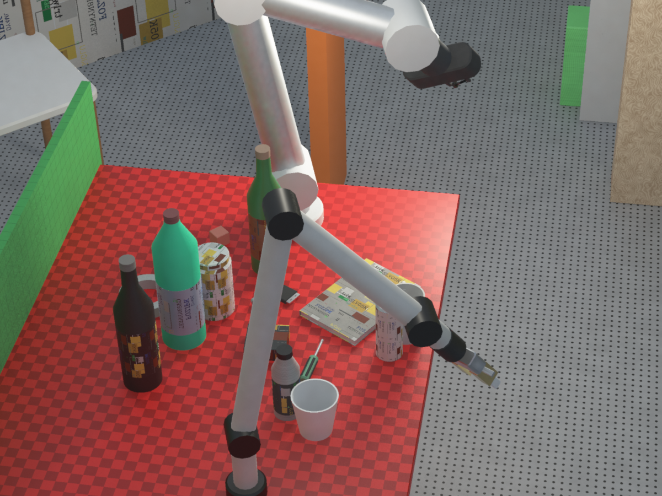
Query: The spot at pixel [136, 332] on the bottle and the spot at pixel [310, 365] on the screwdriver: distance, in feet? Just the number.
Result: 1.2
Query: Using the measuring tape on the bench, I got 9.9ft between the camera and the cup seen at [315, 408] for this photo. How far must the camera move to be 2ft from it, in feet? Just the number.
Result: 7.9
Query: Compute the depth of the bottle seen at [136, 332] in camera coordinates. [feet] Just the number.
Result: 9.8
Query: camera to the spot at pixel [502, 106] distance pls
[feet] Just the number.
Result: 17.1
